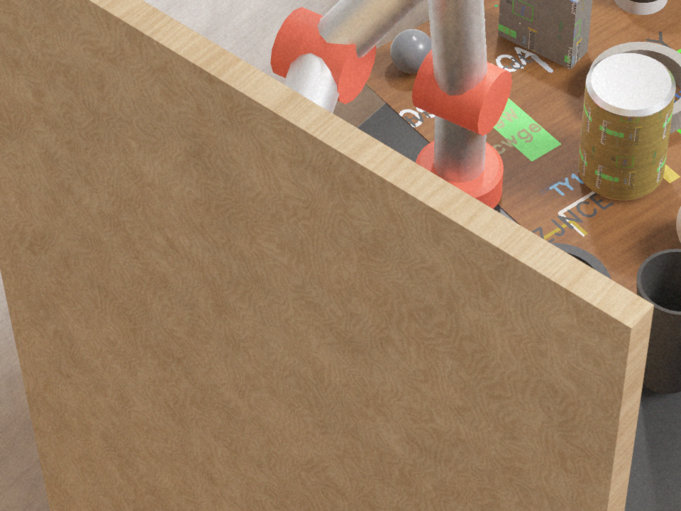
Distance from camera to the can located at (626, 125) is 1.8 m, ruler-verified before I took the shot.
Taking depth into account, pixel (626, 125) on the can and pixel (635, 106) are 0.02 m apart.
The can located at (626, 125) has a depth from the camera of 1.8 m.
